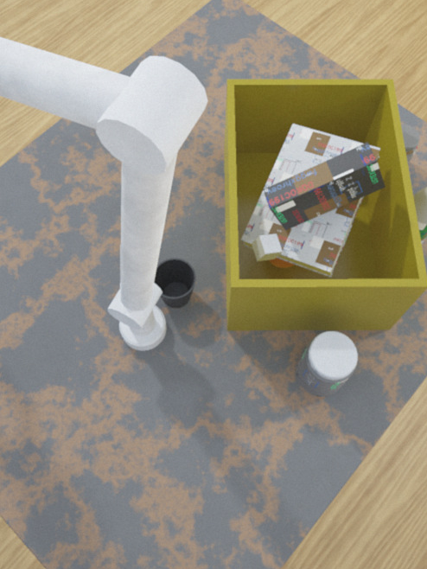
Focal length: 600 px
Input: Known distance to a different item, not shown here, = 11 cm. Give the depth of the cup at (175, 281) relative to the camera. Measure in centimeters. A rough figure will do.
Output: Around 115 cm
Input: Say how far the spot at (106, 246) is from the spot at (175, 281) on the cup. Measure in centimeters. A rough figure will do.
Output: Around 16 cm
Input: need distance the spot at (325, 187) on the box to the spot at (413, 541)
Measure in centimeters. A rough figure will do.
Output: Around 136 cm
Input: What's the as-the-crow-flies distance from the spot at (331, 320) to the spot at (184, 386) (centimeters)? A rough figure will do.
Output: Around 28 cm
